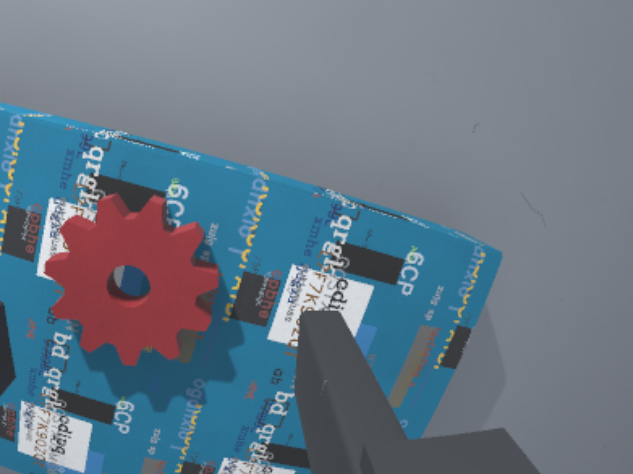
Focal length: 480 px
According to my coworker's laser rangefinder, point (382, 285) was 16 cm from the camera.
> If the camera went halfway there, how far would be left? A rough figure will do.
8 cm
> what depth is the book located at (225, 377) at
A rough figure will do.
16 cm
